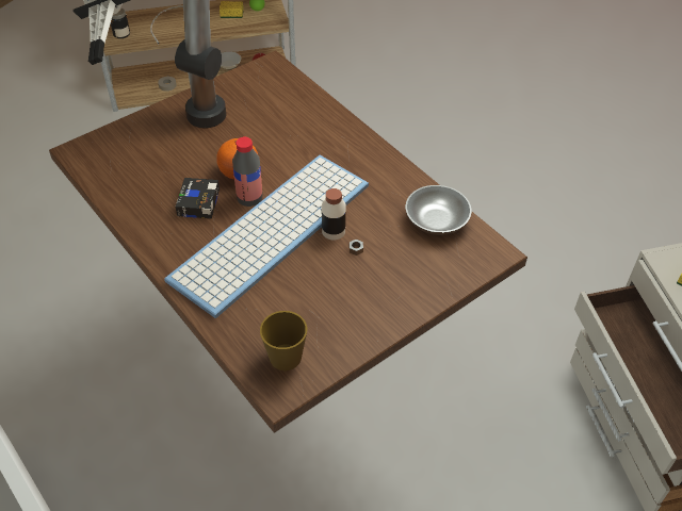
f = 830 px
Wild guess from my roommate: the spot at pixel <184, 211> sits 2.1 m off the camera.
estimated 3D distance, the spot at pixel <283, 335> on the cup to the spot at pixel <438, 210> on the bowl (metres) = 0.4
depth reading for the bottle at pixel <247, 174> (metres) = 1.6
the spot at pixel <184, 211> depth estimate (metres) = 1.6
